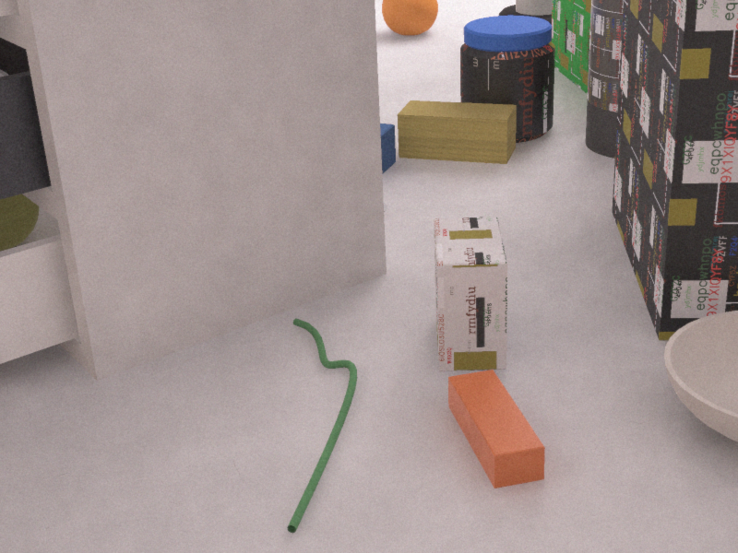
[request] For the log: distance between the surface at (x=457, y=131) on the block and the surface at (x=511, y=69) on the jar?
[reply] 72 mm.
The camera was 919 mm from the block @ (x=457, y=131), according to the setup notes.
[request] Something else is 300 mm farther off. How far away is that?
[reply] 1219 mm.
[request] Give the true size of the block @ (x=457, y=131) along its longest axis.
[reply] 100 mm.
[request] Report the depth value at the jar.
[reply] 931 mm.
